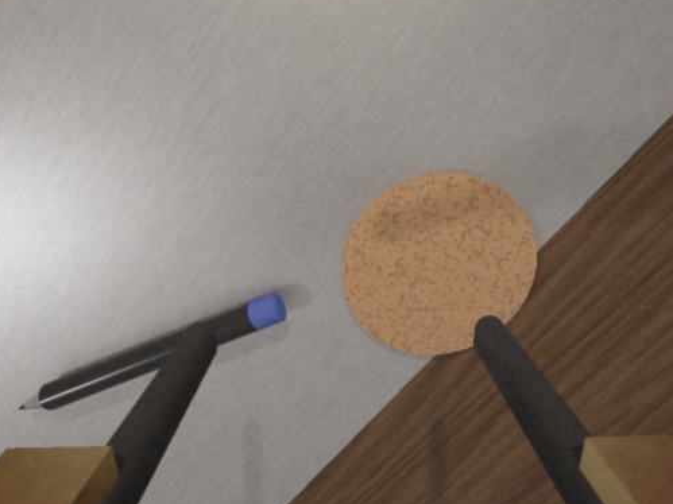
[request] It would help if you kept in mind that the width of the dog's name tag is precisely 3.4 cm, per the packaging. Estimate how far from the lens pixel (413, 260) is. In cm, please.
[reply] The camera depth at pixel (413, 260) is 18.2 cm.
